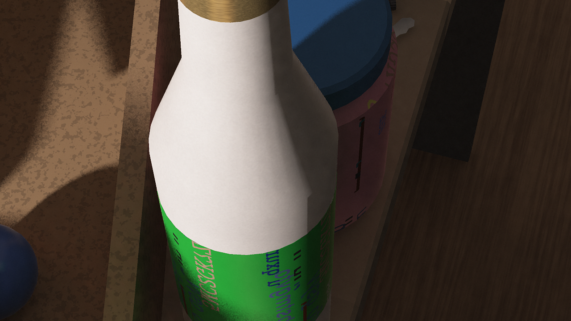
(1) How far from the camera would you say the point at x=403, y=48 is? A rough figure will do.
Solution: Around 22 in.
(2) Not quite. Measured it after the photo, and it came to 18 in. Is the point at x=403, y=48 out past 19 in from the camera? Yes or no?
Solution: No.
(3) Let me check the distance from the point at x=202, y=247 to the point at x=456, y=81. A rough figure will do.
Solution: Around 33 in.
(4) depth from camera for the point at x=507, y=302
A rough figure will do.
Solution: Around 45 in.
